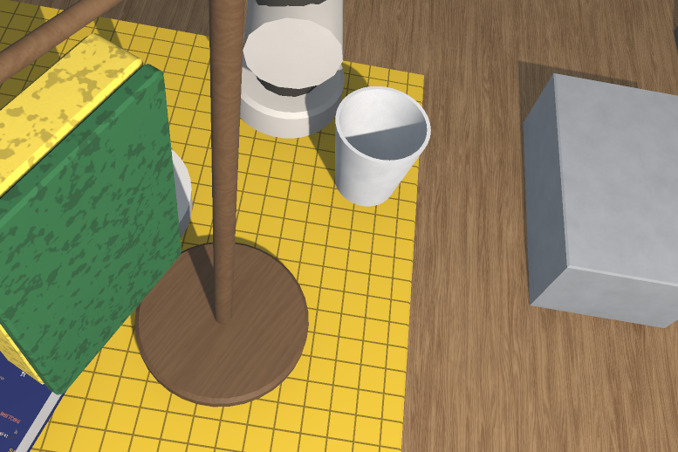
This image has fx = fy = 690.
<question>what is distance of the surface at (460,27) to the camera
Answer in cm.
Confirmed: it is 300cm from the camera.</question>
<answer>300cm.</answer>
